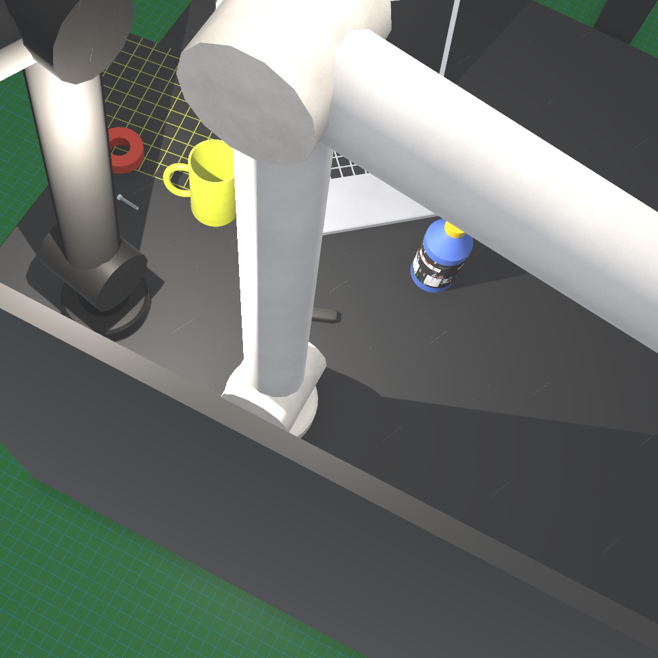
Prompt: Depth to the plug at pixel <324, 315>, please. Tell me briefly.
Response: Its depth is about 1.166 metres.

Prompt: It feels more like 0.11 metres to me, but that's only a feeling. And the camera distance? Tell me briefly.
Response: 1.166 metres.

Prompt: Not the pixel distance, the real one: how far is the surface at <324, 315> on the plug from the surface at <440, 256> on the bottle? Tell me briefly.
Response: About 0.181 metres.

